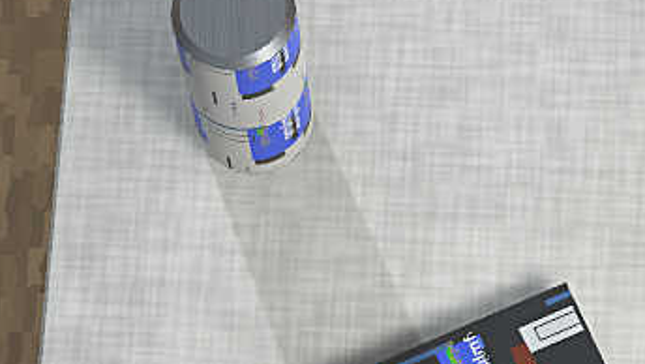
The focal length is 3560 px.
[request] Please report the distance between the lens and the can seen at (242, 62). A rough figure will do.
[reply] 1.5 m
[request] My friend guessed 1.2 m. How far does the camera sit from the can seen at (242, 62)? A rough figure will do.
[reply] 1.5 m
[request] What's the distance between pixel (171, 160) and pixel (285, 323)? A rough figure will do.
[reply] 0.1 m
